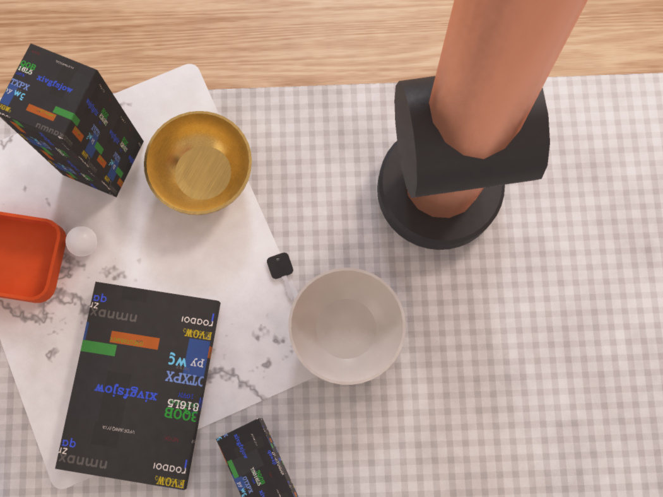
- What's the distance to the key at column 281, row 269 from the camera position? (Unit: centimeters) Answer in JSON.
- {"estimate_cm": 89.5}
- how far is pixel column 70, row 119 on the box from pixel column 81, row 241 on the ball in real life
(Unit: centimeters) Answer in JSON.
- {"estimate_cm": 18.5}
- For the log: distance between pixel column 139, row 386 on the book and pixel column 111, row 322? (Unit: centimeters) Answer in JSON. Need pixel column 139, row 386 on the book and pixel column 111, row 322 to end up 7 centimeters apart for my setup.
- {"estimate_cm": 7.6}
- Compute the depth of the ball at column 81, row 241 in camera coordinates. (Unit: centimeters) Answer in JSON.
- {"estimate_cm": 87}
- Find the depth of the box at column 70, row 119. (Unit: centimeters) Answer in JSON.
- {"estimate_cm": 72.5}
